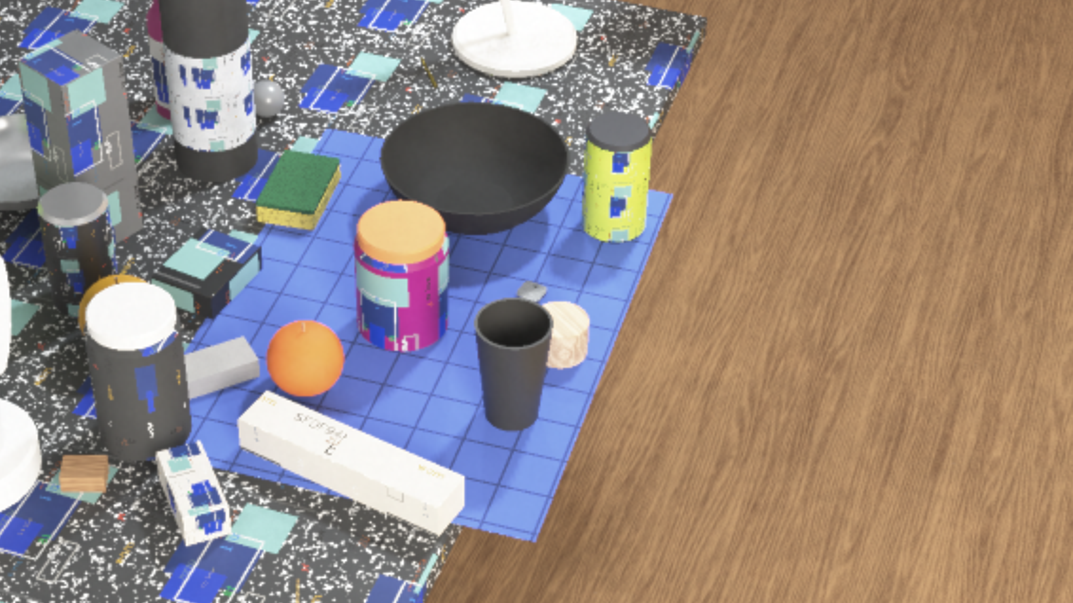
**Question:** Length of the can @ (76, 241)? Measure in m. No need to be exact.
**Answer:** 0.1

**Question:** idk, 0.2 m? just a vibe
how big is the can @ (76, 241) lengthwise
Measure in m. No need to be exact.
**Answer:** 0.1

